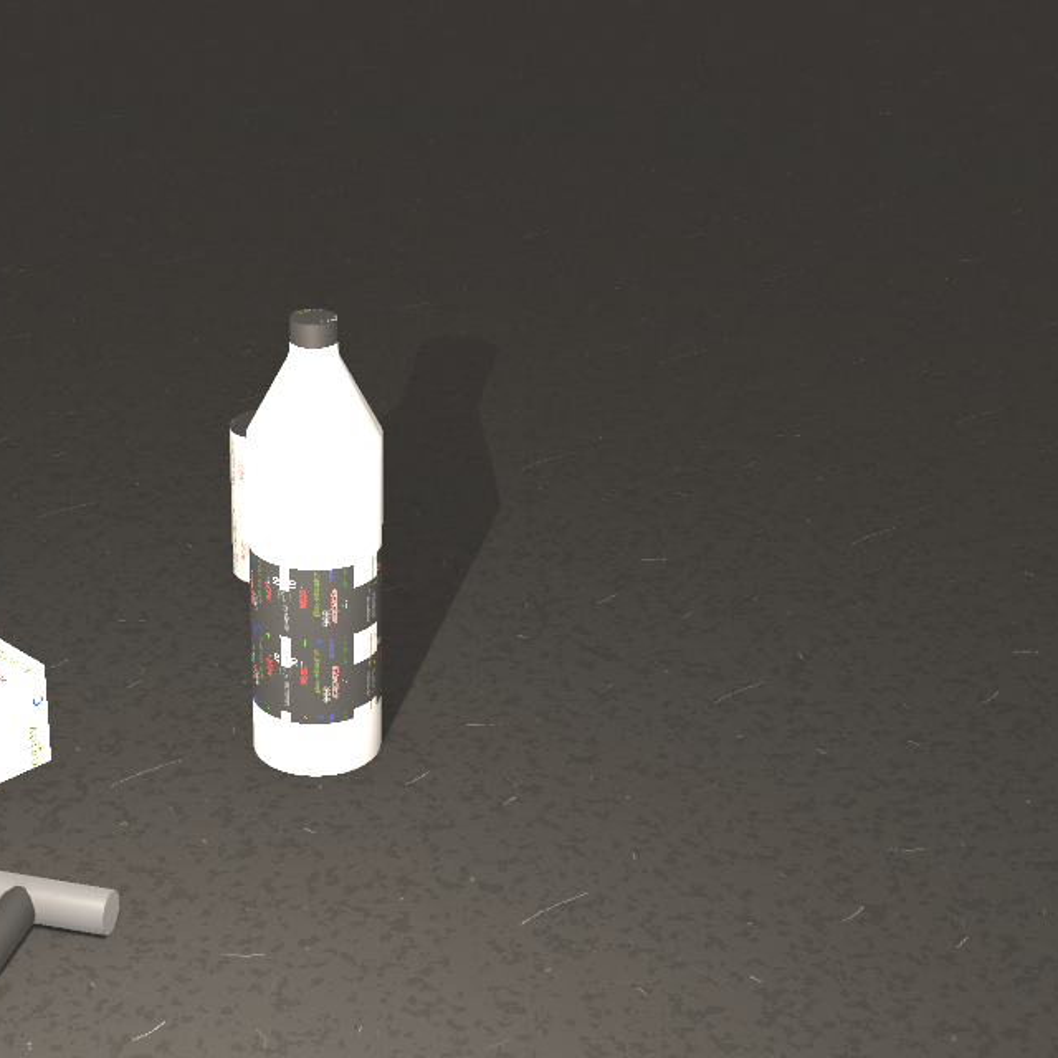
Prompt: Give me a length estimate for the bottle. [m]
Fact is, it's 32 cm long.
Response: 0.32 m

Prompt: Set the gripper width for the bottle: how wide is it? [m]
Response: 0.09 m

